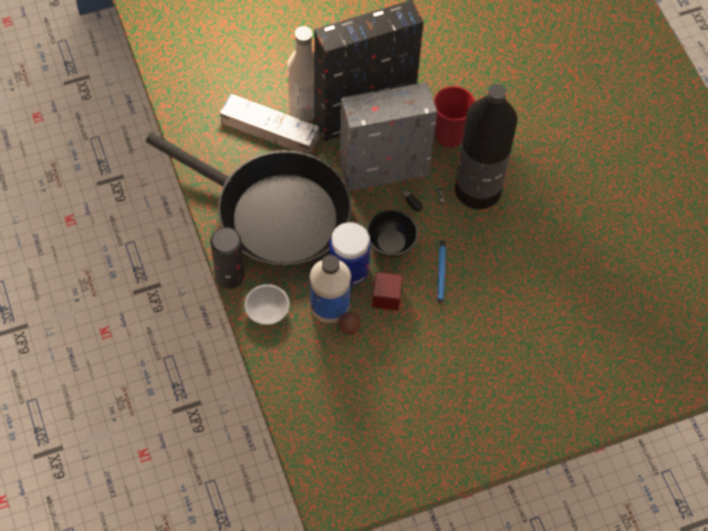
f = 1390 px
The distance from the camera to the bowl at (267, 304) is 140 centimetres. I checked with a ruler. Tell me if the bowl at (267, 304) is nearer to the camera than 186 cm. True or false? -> True
